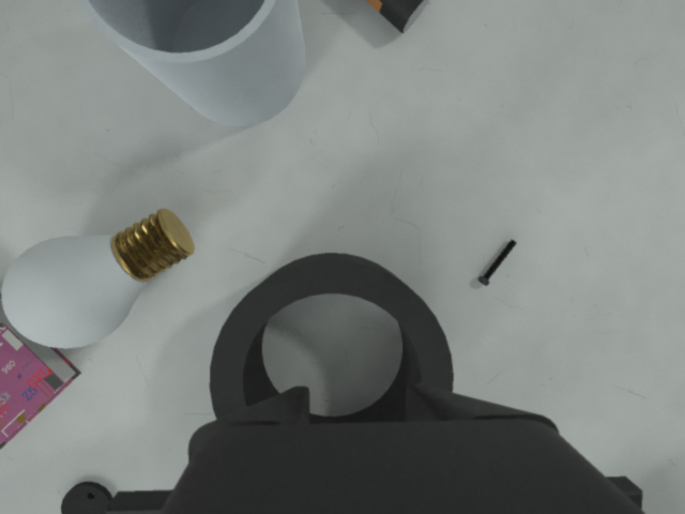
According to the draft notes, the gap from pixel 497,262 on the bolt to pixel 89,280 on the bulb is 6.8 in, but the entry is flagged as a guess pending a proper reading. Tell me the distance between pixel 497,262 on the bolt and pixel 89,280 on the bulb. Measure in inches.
7.6 in
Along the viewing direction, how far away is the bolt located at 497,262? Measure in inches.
8.6 in
